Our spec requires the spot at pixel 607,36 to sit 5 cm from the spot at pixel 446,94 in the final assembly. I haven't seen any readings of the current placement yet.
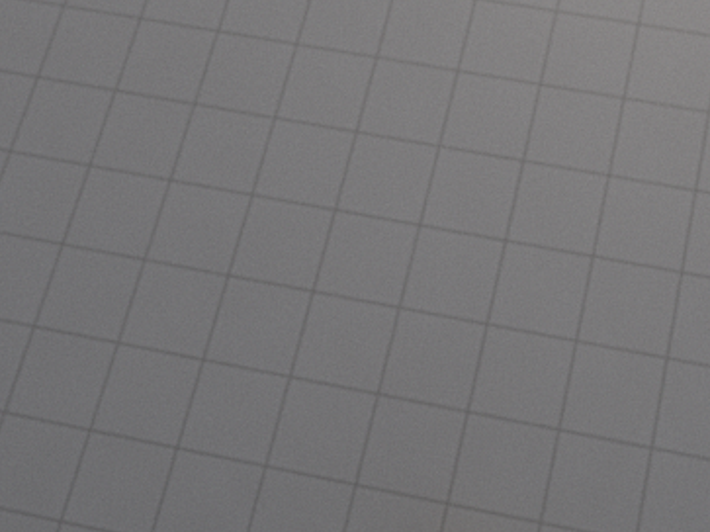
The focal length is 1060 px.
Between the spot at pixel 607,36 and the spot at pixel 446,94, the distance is 4 cm.
